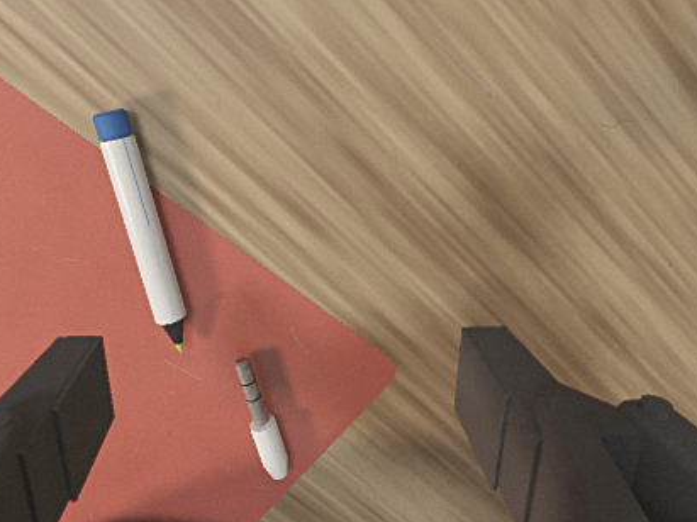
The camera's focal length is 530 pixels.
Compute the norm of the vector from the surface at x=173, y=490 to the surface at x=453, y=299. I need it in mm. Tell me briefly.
Approximately 145 mm.
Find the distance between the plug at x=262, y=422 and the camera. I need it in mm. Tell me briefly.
Close to 215 mm.
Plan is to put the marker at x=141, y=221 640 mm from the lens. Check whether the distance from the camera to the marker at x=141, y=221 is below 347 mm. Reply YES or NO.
YES
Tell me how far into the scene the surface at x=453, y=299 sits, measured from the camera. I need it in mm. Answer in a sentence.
The camera is 214 mm from the surface at x=453, y=299.
